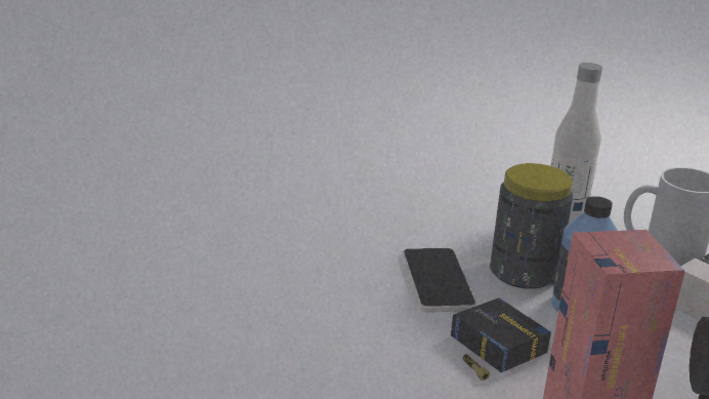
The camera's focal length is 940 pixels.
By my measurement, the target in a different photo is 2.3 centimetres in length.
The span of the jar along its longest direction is 15.1 centimetres.
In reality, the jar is 8.1 centimetres wide.
